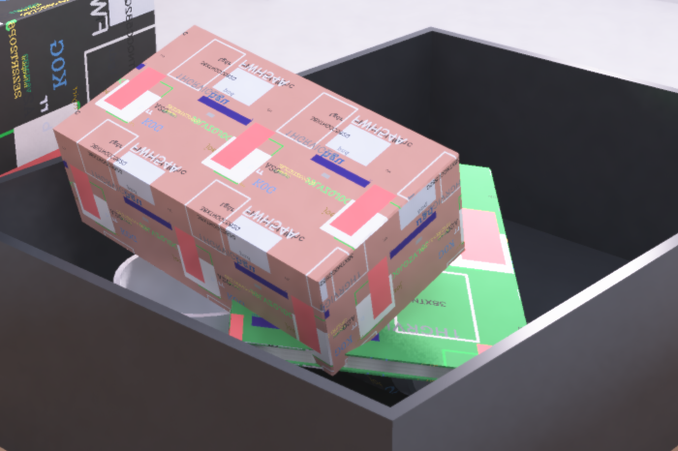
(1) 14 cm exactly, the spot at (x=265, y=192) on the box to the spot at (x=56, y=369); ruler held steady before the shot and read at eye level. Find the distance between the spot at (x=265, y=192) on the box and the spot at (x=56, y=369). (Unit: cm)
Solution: 14 cm
